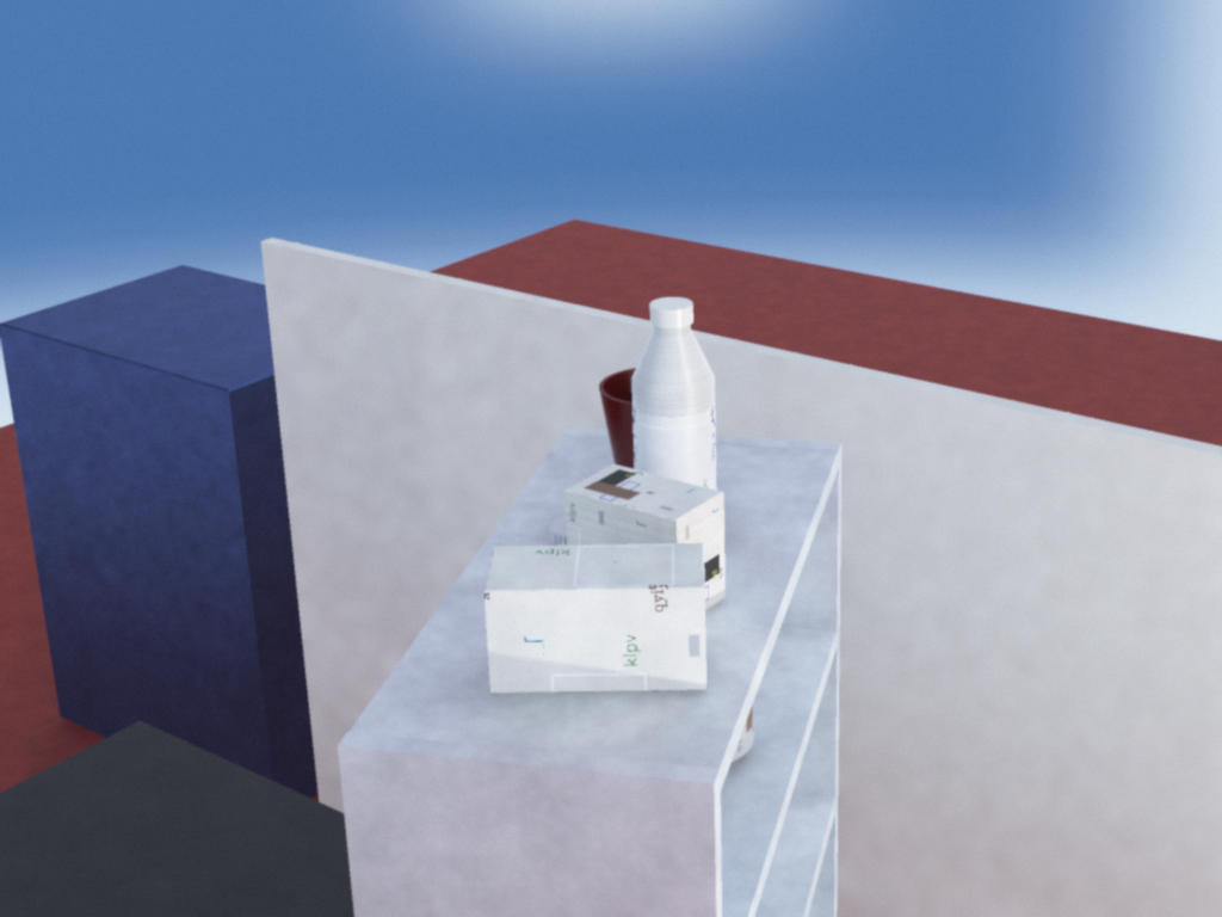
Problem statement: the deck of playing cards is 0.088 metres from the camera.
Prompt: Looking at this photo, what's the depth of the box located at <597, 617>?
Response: 1.24 metres

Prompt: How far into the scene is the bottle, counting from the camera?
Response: 1.4 metres

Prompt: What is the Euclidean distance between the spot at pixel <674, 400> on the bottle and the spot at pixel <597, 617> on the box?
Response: 0.21 metres

